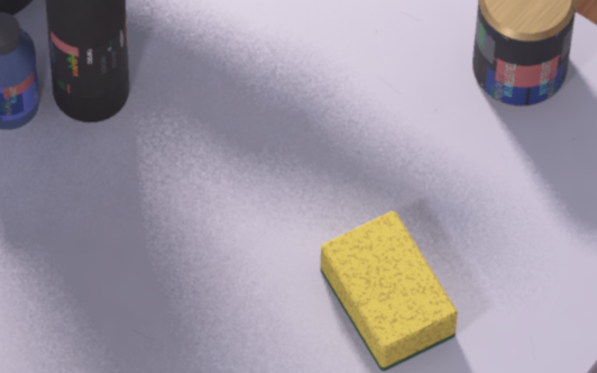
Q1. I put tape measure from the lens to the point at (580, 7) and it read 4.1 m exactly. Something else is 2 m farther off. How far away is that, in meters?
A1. 6.1 m

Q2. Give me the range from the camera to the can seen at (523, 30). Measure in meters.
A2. 3.22 m

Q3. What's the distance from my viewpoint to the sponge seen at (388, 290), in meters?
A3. 3.19 m

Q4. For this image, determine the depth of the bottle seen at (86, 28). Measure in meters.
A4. 3.17 m

